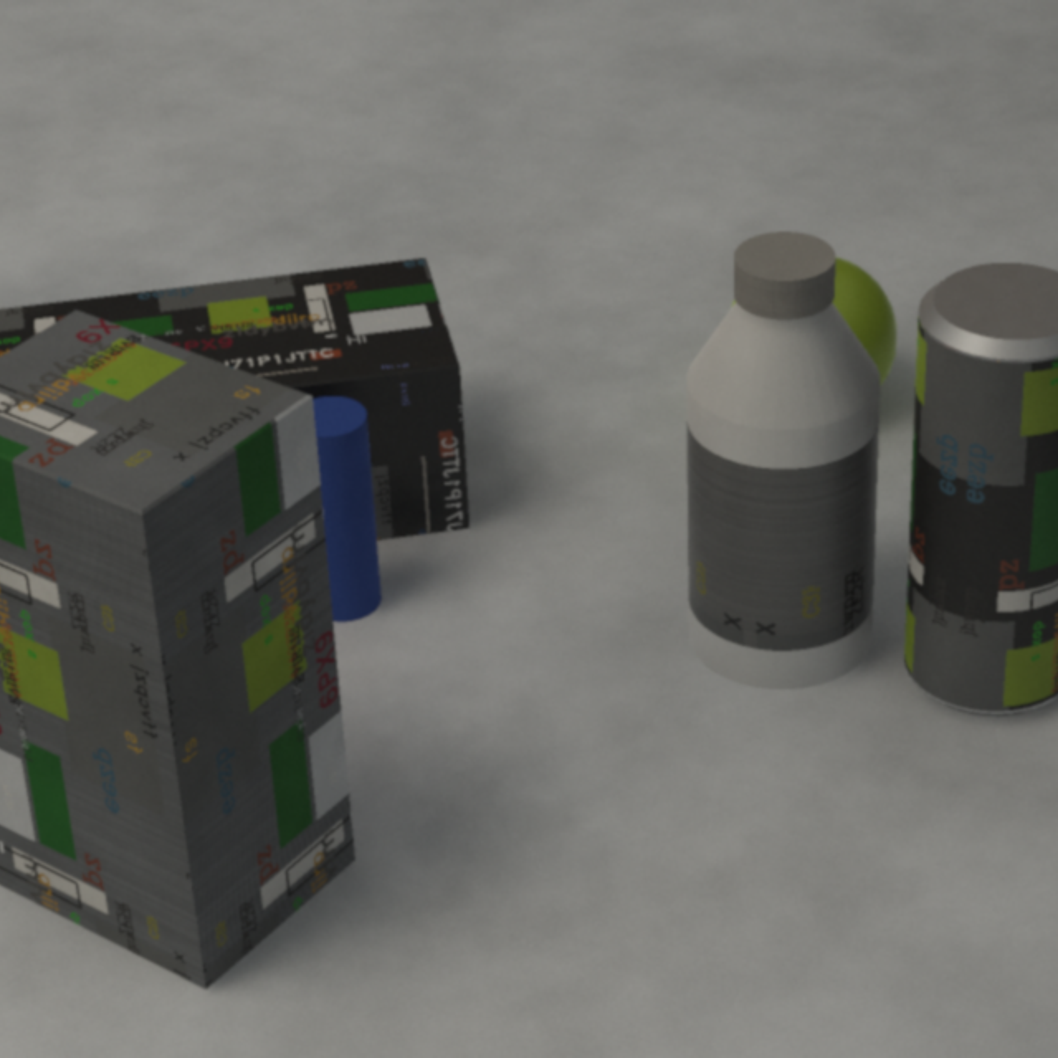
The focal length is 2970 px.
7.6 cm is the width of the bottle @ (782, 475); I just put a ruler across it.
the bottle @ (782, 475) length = 19.4 cm
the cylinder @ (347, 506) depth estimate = 126.1 cm
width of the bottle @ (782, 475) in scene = 7.6 cm
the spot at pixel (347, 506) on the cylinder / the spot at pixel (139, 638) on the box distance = 25.4 cm
